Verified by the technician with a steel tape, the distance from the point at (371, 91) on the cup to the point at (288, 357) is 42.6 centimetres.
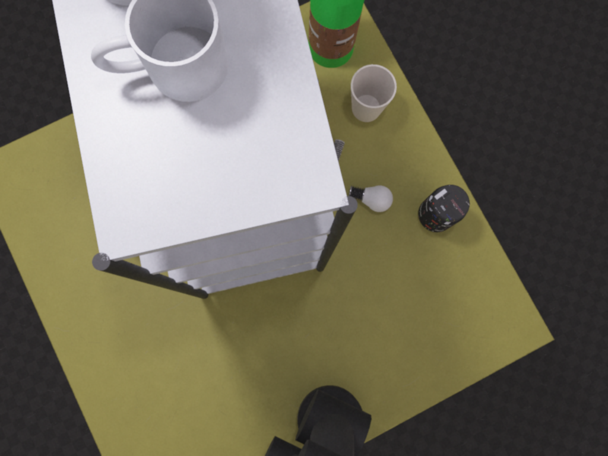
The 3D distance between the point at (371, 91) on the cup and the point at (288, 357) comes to 42.6 centimetres.
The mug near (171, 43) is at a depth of 45 centimetres.
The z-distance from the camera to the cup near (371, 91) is 95.2 centimetres.
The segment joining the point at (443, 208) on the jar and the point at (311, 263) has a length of 21 centimetres.
